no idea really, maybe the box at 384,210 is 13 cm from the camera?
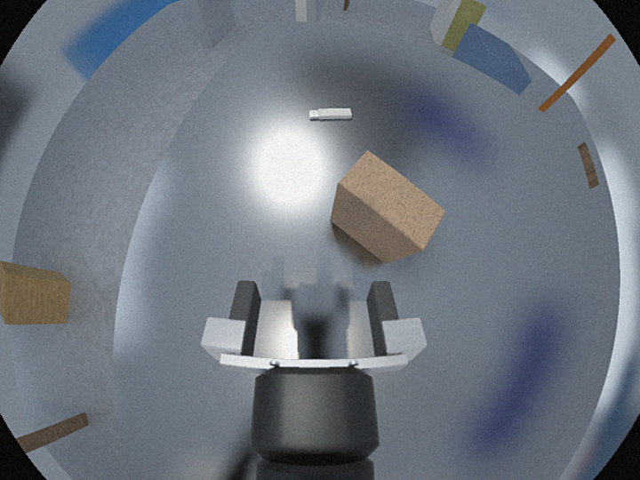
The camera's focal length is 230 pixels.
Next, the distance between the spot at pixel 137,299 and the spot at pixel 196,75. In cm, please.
210.7

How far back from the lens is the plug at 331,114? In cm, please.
25.5

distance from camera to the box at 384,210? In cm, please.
14.4

